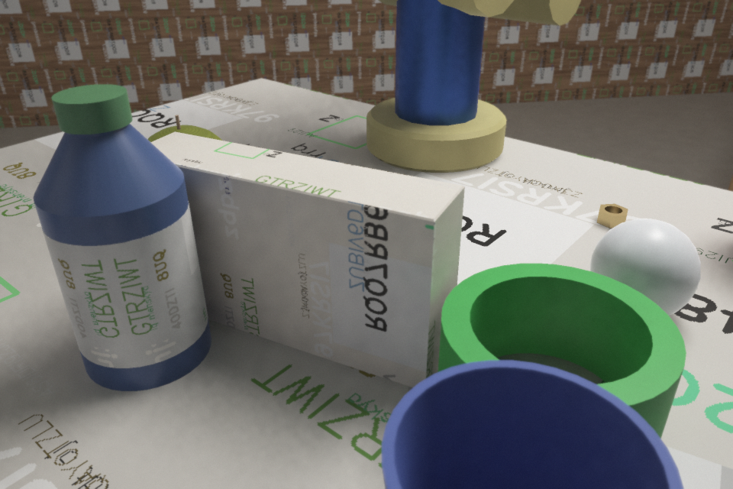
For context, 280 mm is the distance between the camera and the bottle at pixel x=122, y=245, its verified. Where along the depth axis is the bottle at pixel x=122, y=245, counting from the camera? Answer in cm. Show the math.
Distance from the camera ≈ 28.0 cm (as stated)
Answer: 28.0 cm
